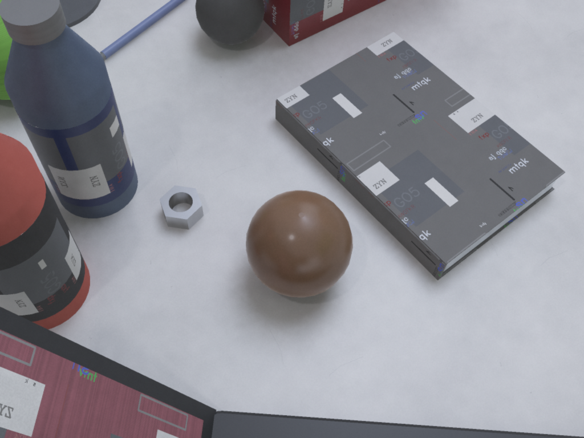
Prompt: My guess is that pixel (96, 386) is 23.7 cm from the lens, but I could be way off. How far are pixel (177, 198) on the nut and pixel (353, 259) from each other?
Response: Straight line: 12.9 cm.

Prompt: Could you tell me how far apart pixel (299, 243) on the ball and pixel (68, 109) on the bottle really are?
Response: It comes to 14.9 cm.

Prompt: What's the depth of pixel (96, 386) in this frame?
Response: Looks like 30.3 cm.

